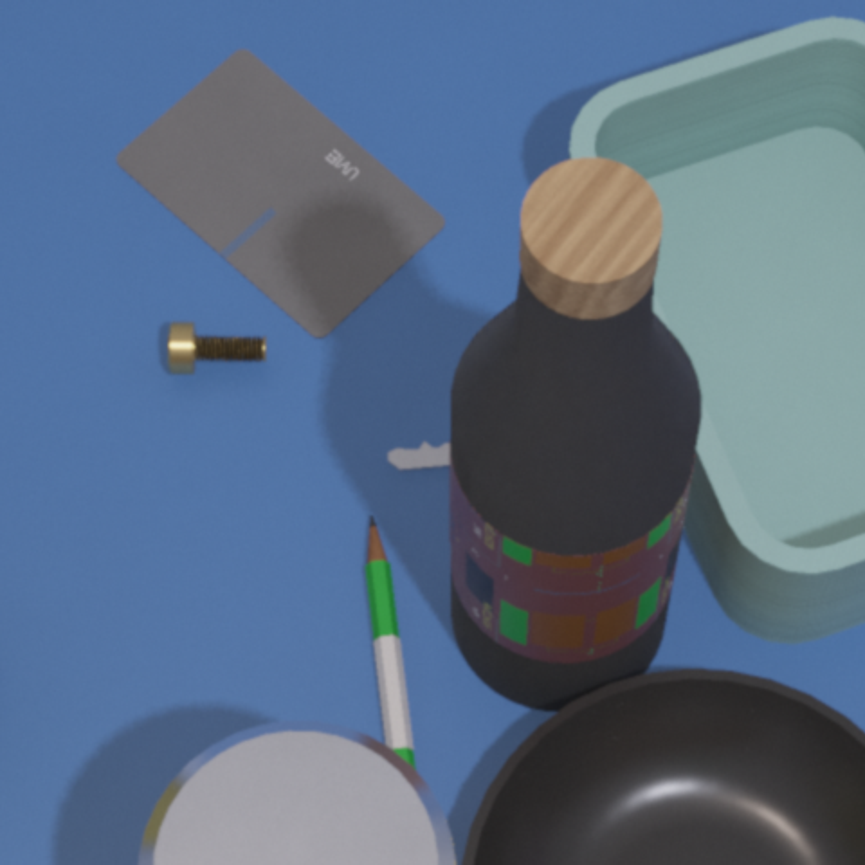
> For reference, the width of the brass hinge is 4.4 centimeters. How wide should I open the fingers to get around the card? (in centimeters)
Width-wise, the card comes in at 5.4 centimeters.
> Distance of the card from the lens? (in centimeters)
Seen from the camera, the card lies at a depth of 92.9 centimeters.
